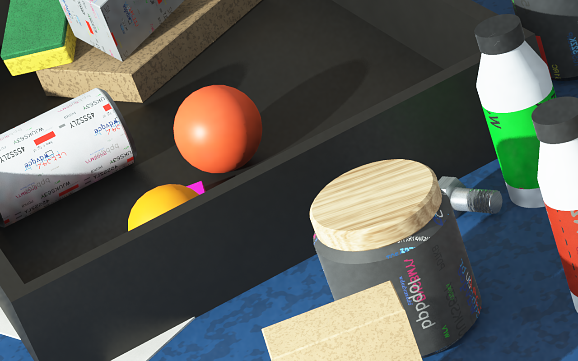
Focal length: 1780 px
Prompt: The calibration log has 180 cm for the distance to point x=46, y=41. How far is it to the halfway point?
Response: 90 cm.

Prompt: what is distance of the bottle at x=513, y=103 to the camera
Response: Around 133 cm.

